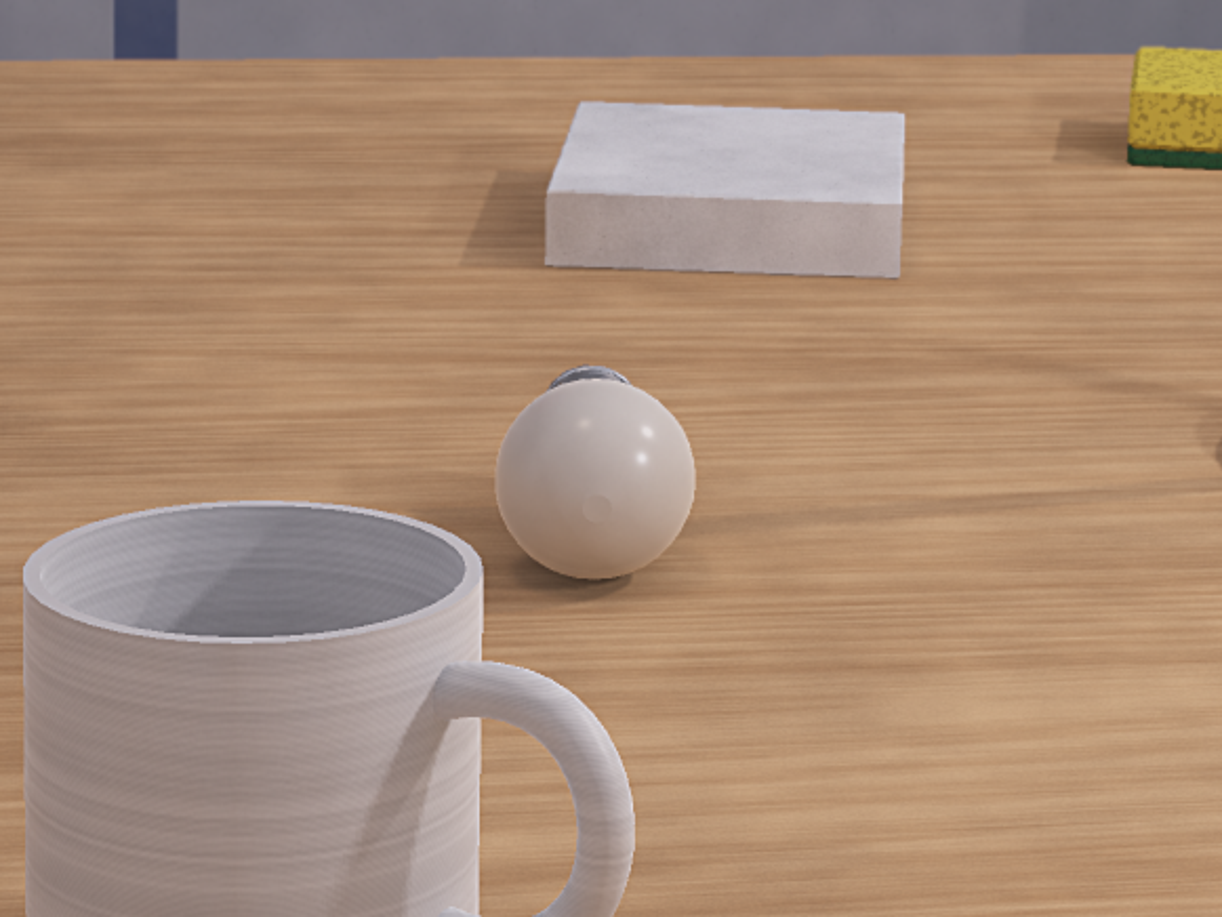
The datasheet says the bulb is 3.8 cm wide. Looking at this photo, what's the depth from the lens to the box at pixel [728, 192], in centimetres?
109.5 cm.

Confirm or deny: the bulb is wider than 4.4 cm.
No.

